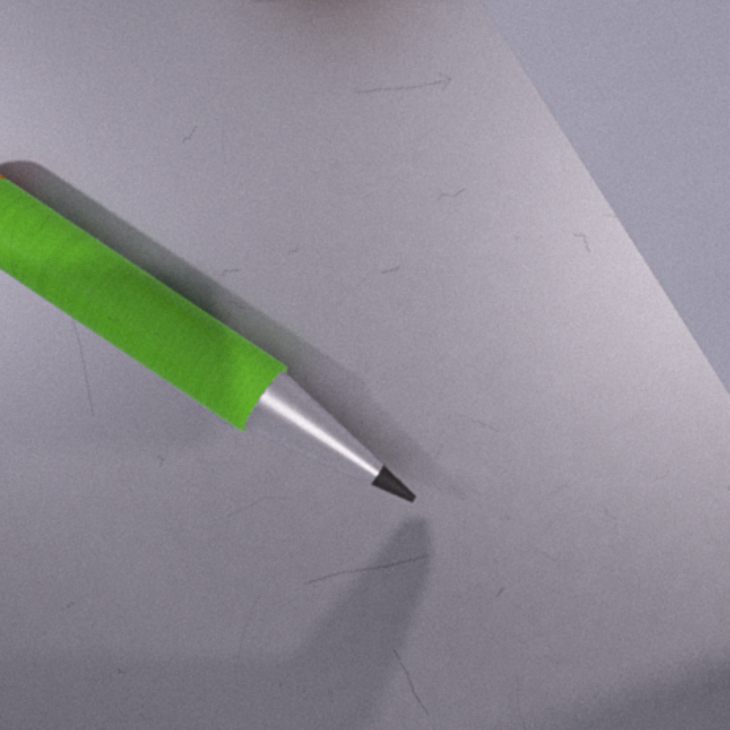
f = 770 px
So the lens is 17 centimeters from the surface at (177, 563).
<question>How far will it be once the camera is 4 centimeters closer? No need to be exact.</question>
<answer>13 centimeters</answer>
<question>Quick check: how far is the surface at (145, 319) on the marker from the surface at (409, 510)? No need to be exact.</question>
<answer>7 centimeters</answer>
